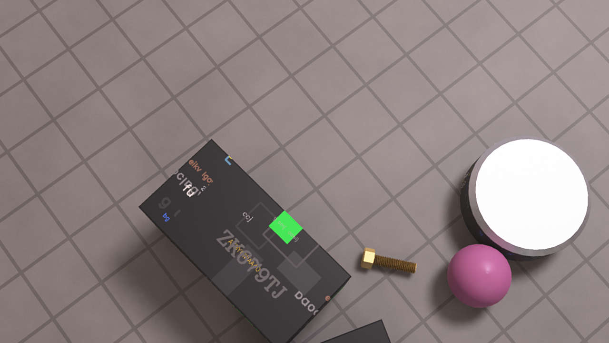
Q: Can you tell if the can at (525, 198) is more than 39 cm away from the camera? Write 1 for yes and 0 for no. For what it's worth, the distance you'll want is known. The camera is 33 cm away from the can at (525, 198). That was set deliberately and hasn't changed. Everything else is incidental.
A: 0.
